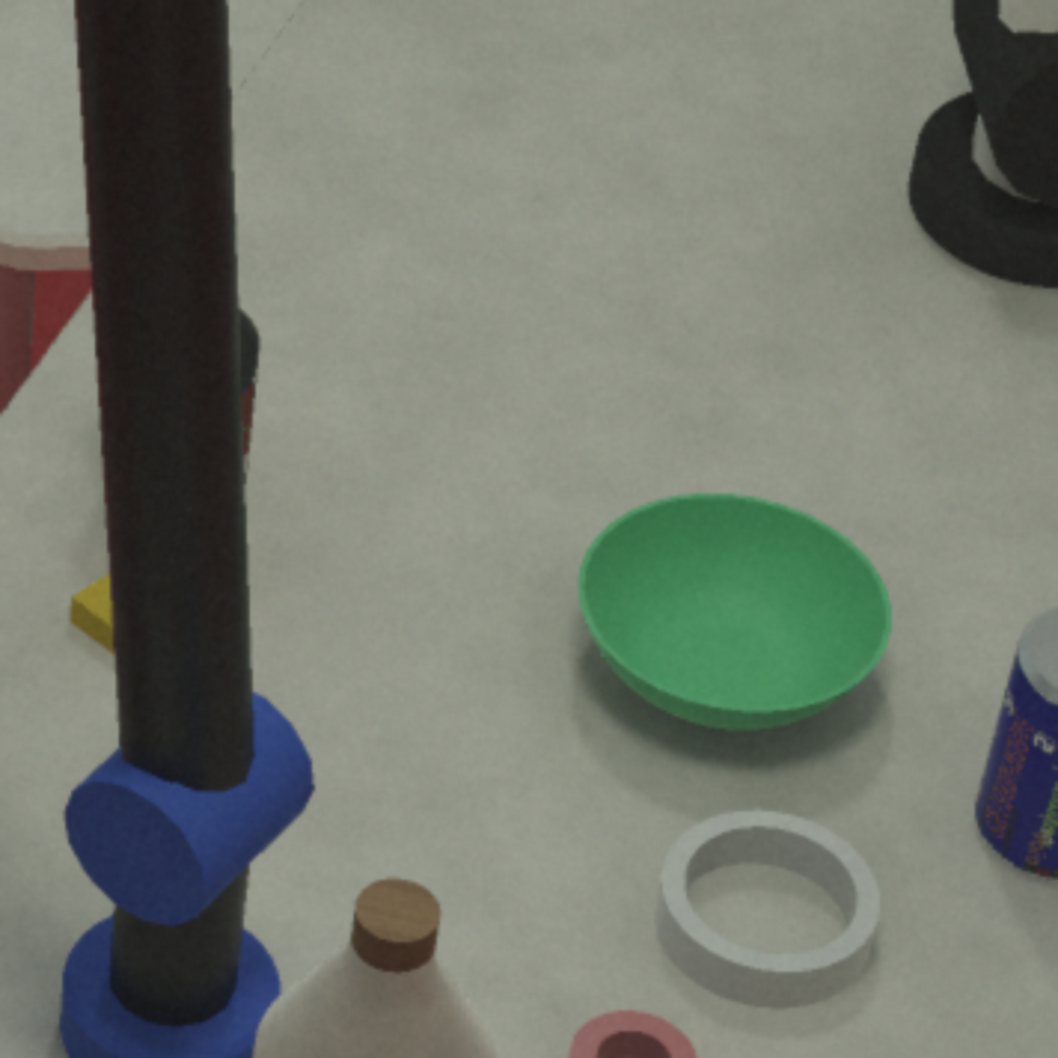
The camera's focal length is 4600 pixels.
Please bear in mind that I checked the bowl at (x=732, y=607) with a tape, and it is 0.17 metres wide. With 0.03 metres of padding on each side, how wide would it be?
0.23 metres
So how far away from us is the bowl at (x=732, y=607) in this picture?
About 2.62 metres
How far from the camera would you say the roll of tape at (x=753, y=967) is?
About 2.4 metres
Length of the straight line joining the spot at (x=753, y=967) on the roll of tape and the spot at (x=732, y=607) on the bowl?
About 0.3 metres
